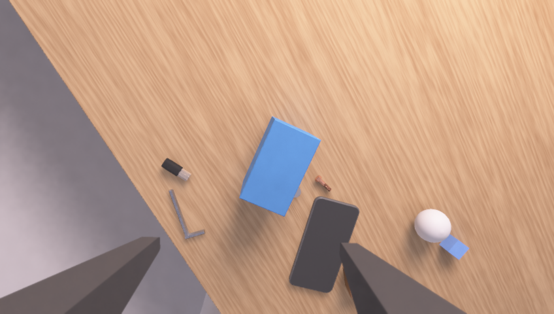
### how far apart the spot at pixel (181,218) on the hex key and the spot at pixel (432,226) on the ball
Approximately 366 millimetres

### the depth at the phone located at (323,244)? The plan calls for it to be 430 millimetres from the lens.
Approximately 456 millimetres

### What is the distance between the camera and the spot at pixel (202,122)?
Approximately 421 millimetres

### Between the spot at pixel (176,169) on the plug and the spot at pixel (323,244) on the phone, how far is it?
Approximately 248 millimetres

